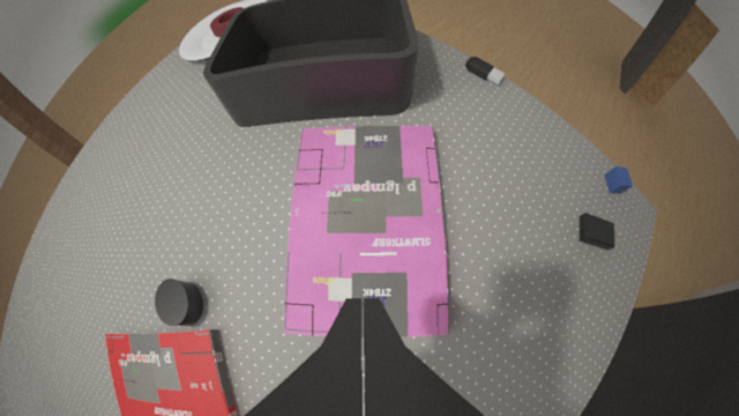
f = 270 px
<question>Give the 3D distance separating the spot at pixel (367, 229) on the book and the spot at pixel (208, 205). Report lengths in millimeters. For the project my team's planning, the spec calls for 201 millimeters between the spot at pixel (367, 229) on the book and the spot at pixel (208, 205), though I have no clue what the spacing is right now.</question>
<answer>The 3D distance between the spot at pixel (367, 229) on the book and the spot at pixel (208, 205) comes to 155 millimeters.</answer>
